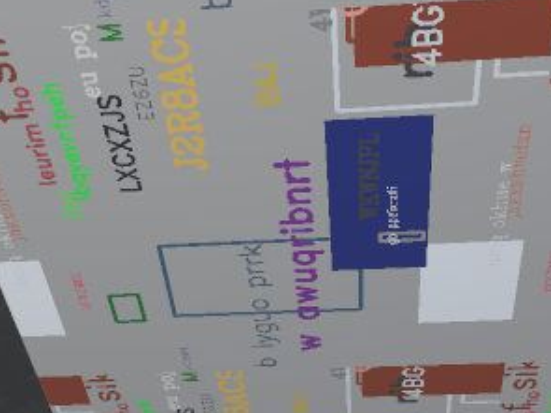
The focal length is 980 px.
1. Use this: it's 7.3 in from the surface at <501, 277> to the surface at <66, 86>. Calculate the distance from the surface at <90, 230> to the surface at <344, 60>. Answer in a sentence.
A string stretched from the surface at <90, 230> to the surface at <344, 60> would measure 4.9 in.
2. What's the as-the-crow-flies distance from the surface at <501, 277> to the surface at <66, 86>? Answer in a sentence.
In the real scene, the surface at <501, 277> and the surface at <66, 86> are separated by 7.3 in, point to point.
